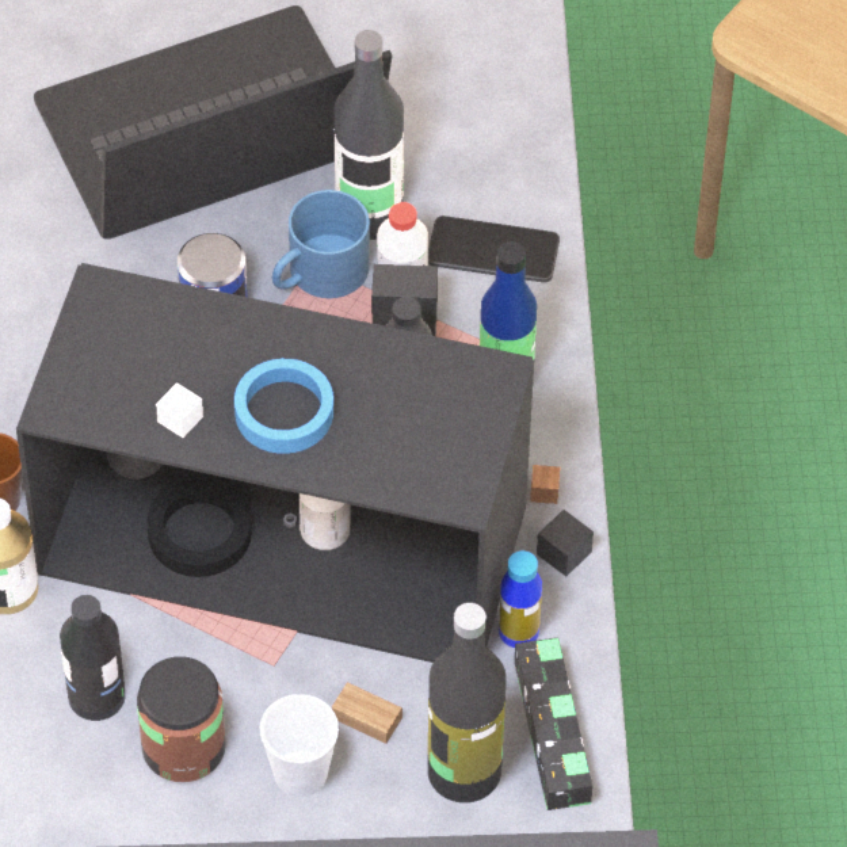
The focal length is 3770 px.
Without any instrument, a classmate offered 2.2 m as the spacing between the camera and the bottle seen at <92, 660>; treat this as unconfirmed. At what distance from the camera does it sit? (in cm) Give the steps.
Real size ≈ 5.9 cm
Edge pixels: (62, 661), (120, 654)
Size in the image = √((120 - 62)² + (661 - 654)²) = 58 px
Distance = focal length · real size / size in the image = 3770 · 5.9 / 58 = 383.5 cm
